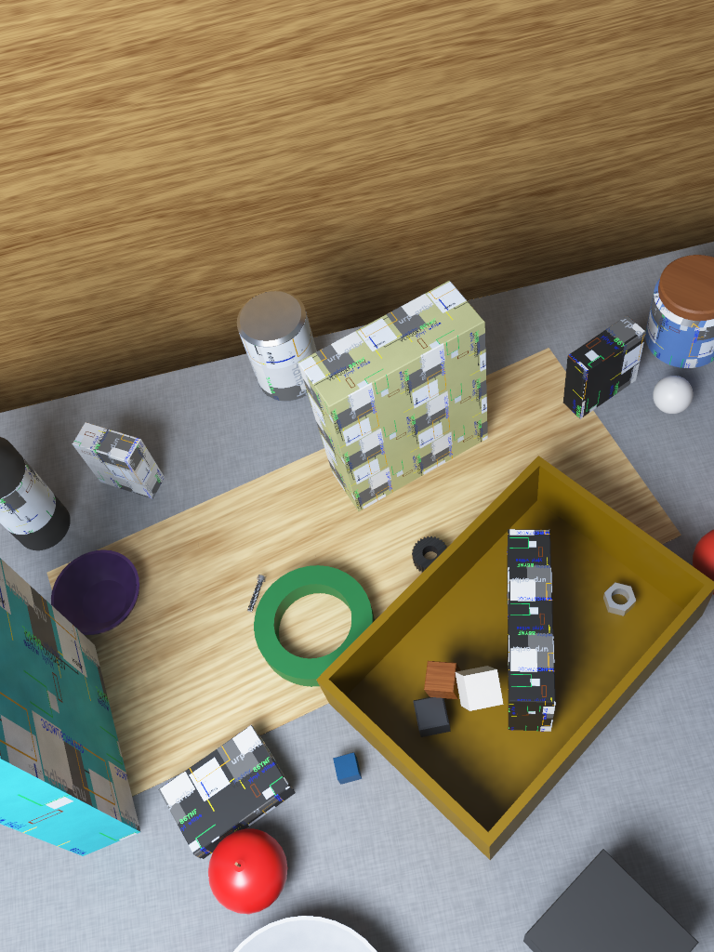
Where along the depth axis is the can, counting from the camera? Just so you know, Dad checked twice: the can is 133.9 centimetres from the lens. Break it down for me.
Depth = 133.9 cm (as stated)
No estimate is needed, so the answer is 133.9 cm.
